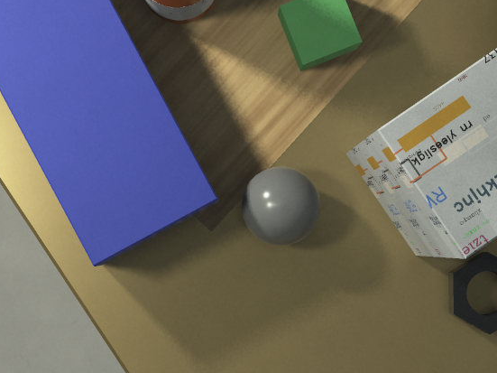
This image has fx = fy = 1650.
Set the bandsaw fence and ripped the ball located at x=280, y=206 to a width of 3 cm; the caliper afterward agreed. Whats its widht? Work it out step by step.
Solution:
True size: about 3.0 cm (your figure)
There's nothing to calculate: the width is 3.0 cm.
